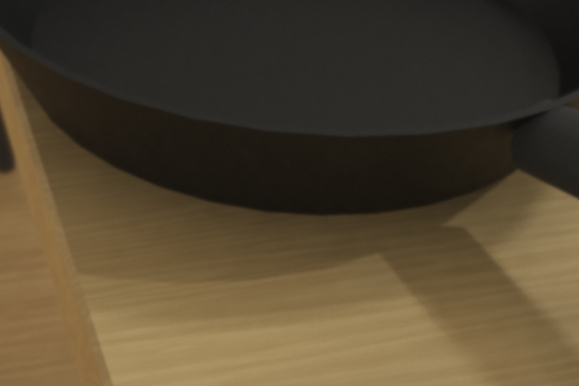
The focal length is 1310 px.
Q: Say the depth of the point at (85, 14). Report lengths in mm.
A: The depth is 470 millimetres.
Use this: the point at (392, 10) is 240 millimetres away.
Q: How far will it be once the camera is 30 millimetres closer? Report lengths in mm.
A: It works out to 210 millimetres.
